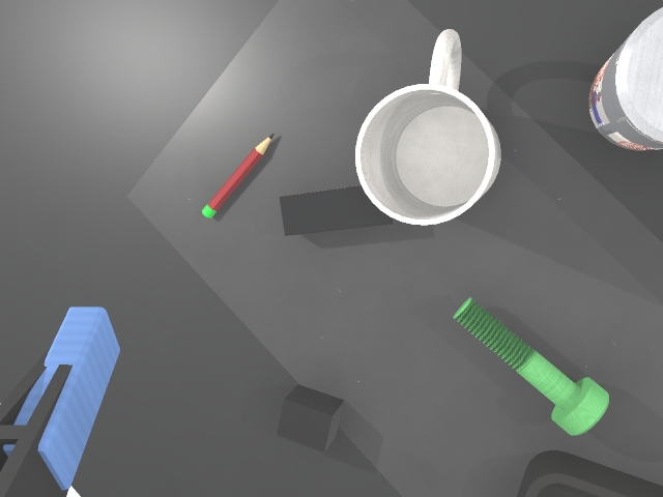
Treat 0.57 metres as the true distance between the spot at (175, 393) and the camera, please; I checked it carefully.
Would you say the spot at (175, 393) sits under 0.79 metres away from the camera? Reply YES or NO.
YES
